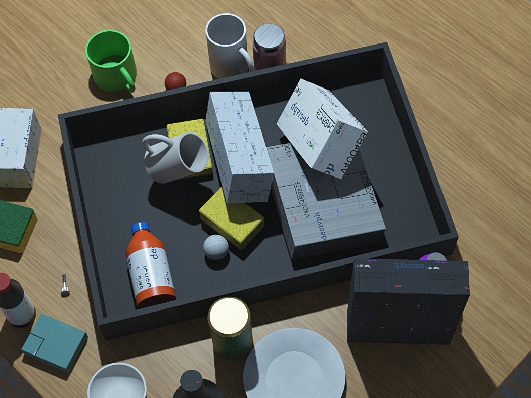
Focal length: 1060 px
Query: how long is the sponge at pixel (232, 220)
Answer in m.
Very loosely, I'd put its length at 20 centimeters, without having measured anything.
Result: 0.1 meters
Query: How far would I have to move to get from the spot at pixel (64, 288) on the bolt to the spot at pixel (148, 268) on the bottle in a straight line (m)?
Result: 0.16 meters
